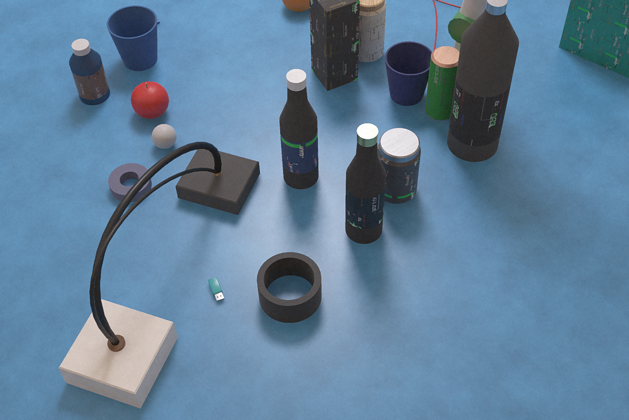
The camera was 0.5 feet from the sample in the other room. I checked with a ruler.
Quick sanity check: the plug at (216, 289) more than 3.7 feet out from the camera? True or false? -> true
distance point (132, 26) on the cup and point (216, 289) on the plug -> Approximately 2 feet.
